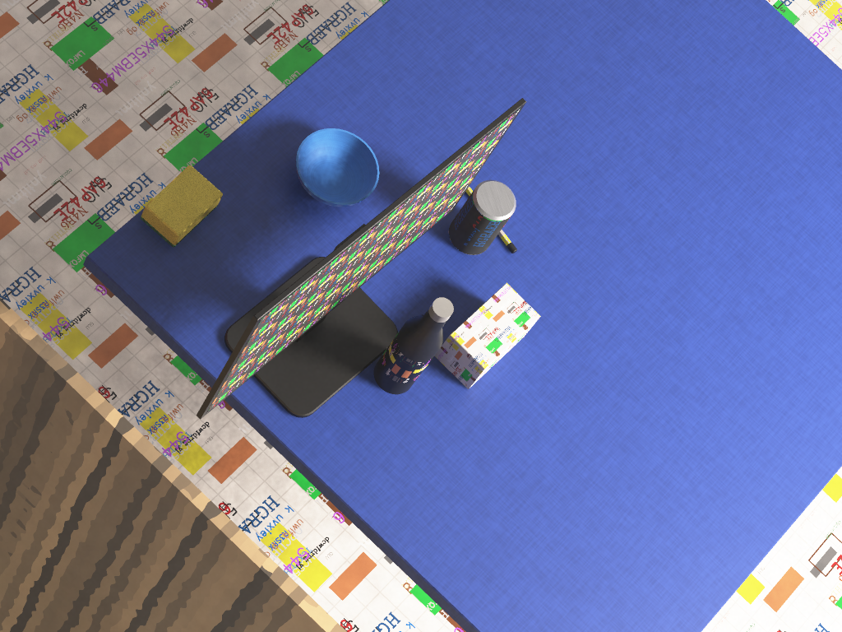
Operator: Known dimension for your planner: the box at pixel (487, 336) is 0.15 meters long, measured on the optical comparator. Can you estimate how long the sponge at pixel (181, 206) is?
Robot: Along its longest axis, the sponge at pixel (181, 206) measures 0.11 meters.
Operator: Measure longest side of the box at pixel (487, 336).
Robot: Along its longest axis, the box at pixel (487, 336) measures 0.15 meters.
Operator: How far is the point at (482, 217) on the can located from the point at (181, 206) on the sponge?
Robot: Taking depth into account, the point at (482, 217) on the can and the point at (181, 206) on the sponge are 0.44 meters apart.
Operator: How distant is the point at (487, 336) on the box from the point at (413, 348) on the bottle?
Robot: The vector from the point at (413, 348) on the bottle to the point at (487, 336) on the box has a length of 0.17 meters.
